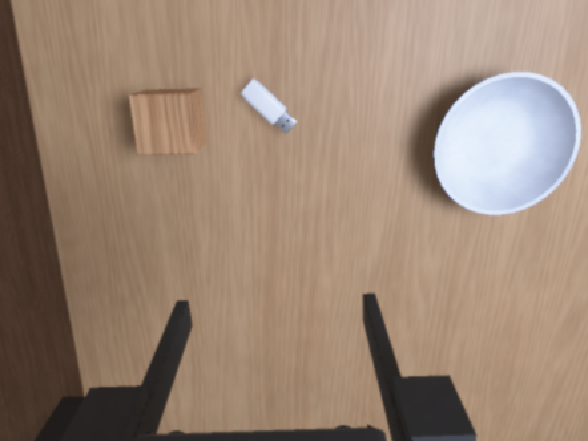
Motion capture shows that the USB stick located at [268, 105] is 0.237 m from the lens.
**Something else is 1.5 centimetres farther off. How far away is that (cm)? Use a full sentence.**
That would be 25.2 centimetres.

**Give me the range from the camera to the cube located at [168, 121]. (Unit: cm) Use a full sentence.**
The scene depth at the cube located at [168, 121] is 21.6 centimetres.

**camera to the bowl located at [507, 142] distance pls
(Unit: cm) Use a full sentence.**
The camera is separated from the bowl located at [507, 142] by 24.9 centimetres.

